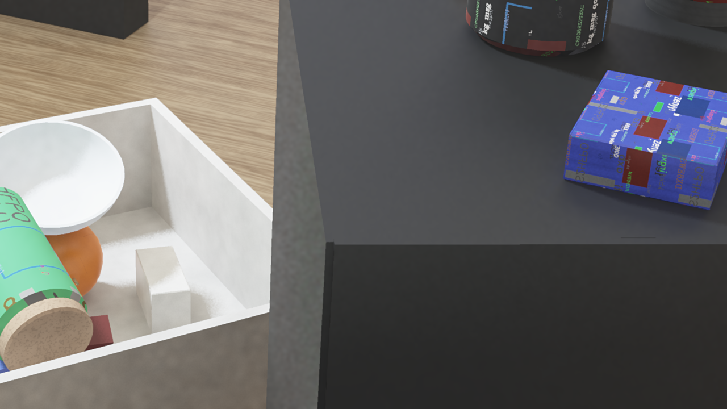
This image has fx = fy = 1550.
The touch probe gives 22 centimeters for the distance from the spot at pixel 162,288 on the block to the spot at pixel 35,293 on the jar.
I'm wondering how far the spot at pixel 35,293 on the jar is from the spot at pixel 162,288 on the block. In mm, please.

The spot at pixel 162,288 on the block and the spot at pixel 35,293 on the jar are 220 millimetres apart.

